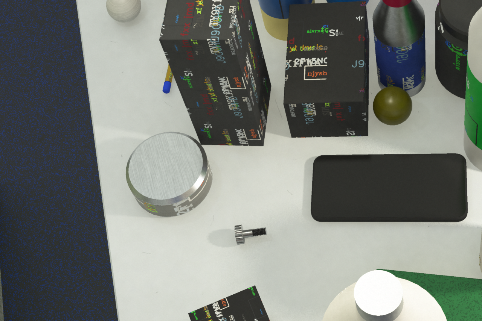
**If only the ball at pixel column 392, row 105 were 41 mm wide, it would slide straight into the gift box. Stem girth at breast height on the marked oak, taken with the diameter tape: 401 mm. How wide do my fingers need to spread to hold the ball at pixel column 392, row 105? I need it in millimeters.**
39 mm.

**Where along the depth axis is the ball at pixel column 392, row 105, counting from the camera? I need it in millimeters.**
1009 mm.

